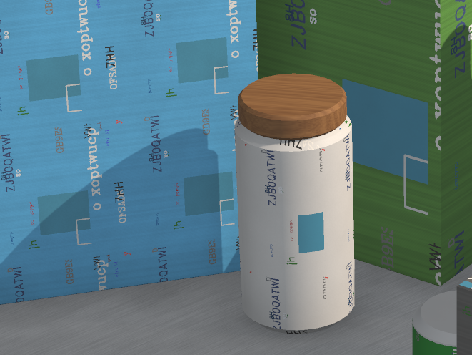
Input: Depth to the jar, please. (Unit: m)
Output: 1.49 m.
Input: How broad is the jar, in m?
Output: 0.07 m.
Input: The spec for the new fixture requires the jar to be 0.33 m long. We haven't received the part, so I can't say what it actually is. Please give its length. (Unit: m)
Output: 0.15 m.
